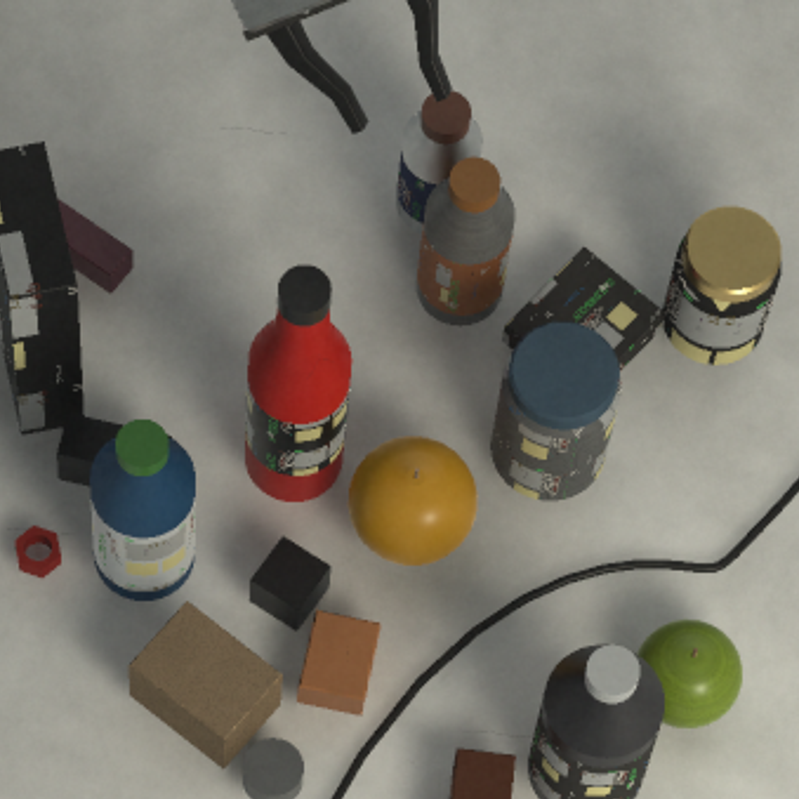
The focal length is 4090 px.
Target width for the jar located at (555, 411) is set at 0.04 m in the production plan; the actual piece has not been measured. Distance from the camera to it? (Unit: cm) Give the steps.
Real size ≈ 6.8 cm
Edges: (498, 399), (611, 422)
Size in pixels = √((611 - 498)² + (422 - 399)²) = 115 px
Depth = focal length × real size / size in pixels = 4090 × 6.8 / 115 = 241.8 cm
